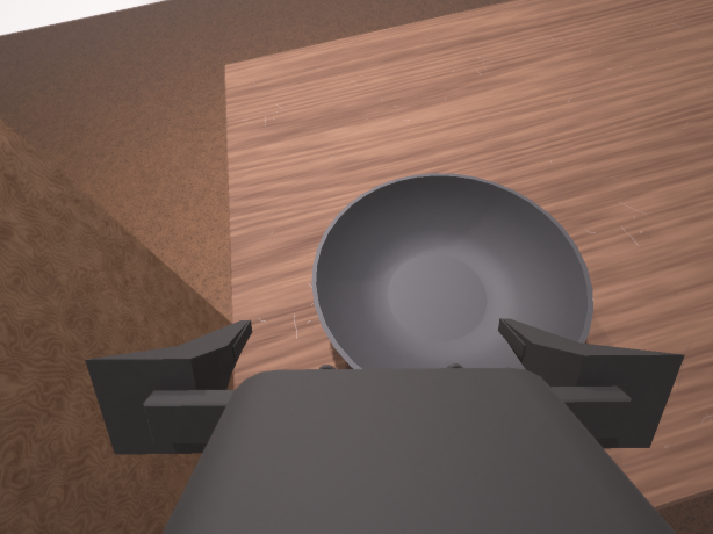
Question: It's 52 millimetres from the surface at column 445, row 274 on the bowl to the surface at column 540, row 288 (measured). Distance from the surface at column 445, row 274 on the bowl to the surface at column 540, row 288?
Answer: The answer is 52 millimetres.

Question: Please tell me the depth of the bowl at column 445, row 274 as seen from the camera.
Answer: 199 millimetres from the camera.

